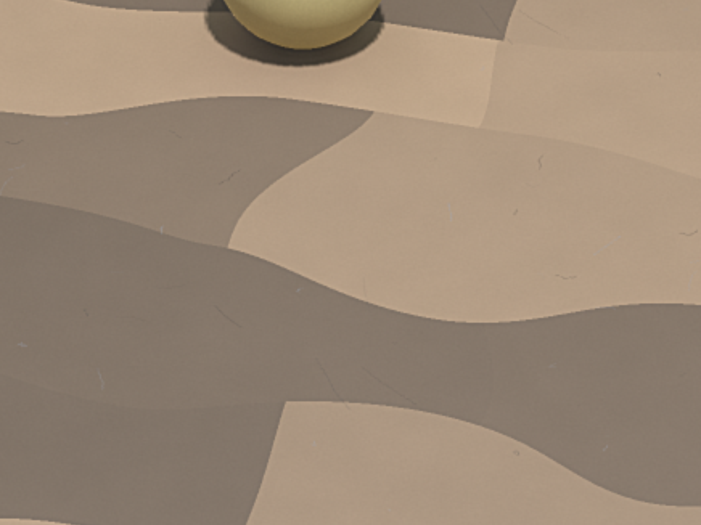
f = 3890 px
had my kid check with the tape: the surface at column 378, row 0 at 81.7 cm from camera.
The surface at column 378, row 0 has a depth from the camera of 81.7 cm.
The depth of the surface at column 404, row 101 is 80.8 cm.
